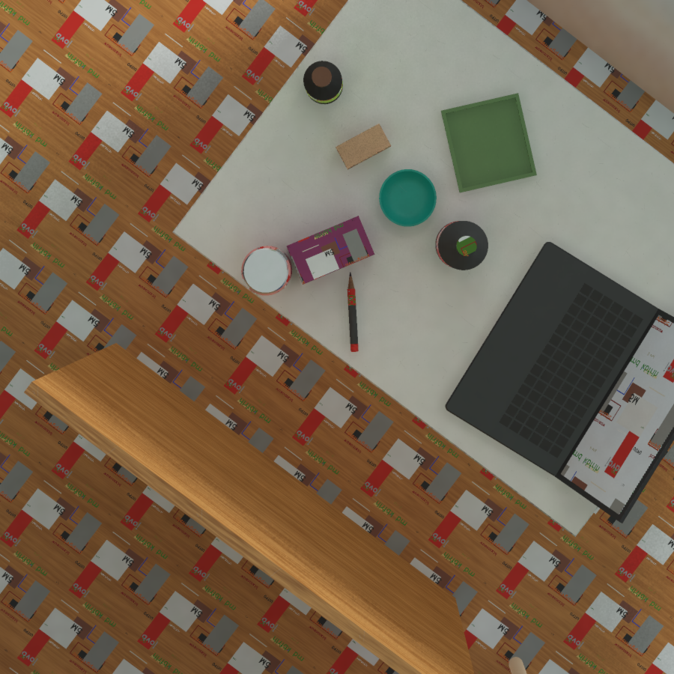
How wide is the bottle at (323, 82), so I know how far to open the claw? The bottle at (323, 82) measures 0.06 m across.
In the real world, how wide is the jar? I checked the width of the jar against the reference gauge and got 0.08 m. Edge to edge, the jar spans 0.08 m.
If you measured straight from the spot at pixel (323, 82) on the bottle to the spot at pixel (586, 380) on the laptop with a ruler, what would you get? The straight-line distance between the spot at pixel (323, 82) on the bottle and the spot at pixel (586, 380) on the laptop is 0.69 m.
